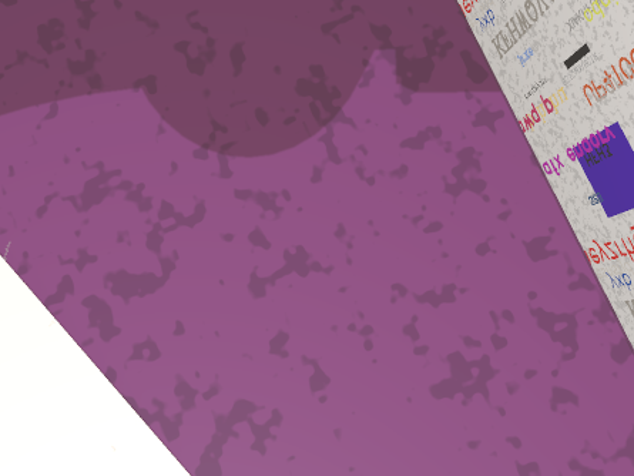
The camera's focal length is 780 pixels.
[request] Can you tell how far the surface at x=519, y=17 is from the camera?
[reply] 672 millimetres
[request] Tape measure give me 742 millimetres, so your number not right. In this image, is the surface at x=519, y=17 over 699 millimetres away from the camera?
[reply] Yes
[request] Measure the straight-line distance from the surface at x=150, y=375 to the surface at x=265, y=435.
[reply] 44 millimetres
